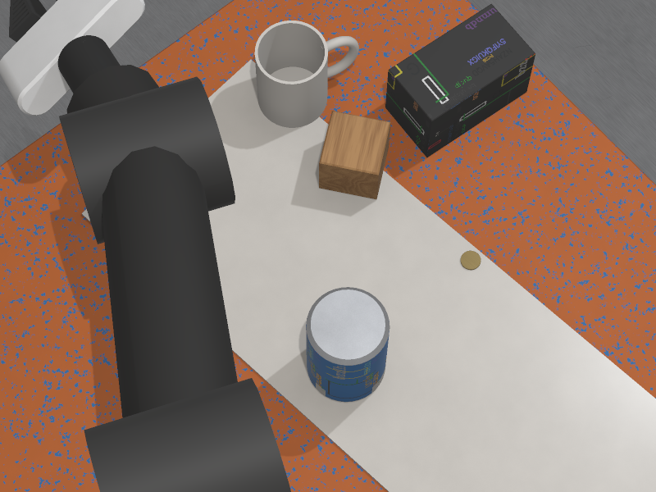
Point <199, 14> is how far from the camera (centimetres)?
259.3
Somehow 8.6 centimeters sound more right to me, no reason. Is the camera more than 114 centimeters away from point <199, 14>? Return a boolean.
true
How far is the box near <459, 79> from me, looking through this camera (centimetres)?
165.4
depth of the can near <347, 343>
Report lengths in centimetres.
151.1
